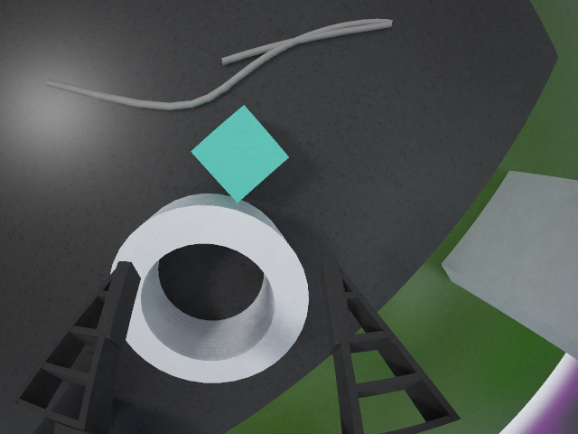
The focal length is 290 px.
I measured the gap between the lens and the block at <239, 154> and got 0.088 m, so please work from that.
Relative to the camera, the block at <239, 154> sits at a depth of 0.088 m.
